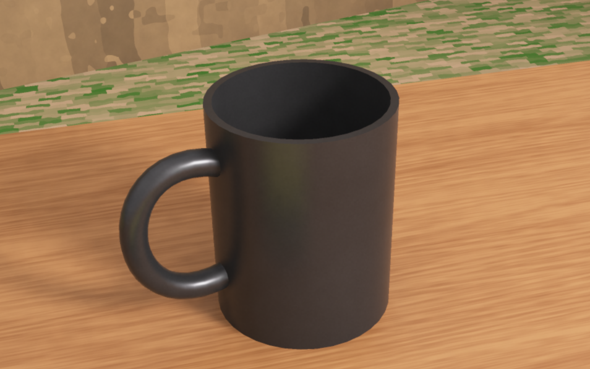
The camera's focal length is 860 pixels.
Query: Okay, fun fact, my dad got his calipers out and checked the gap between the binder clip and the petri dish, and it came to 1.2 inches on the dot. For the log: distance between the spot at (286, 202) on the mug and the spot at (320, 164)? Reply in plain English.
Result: Around 0.7 inches.
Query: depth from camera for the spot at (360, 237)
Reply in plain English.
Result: Around 11.9 inches.
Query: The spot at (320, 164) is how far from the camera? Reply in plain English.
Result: Roughly 11.1 inches.
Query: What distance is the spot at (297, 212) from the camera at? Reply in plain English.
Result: Close to 11.4 inches.
